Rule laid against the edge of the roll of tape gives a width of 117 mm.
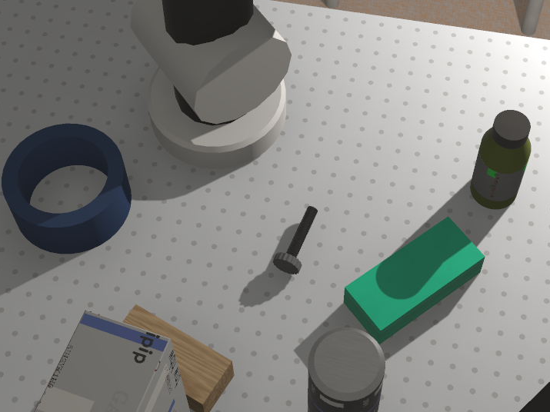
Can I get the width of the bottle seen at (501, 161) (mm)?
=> 46 mm
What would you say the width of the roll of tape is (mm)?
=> From what you told me, 117 mm.
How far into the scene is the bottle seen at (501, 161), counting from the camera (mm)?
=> That's 1052 mm.
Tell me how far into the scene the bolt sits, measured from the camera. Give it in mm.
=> It's 1063 mm away.
